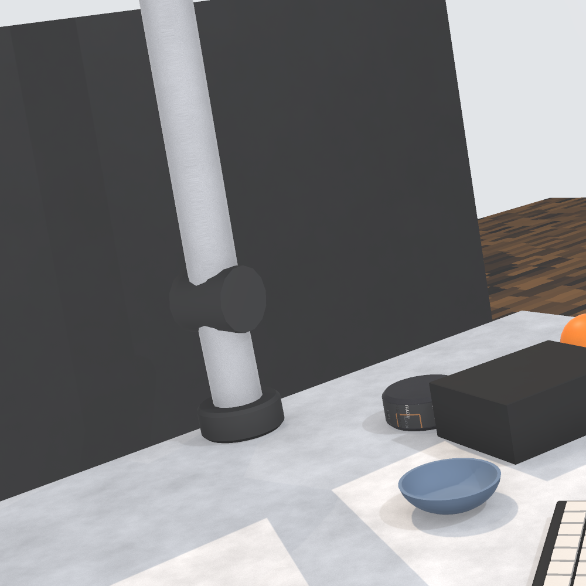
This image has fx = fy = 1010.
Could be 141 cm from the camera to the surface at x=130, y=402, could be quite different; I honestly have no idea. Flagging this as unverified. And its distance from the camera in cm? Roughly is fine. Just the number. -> 121
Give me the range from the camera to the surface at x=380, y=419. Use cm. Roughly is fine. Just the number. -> 109
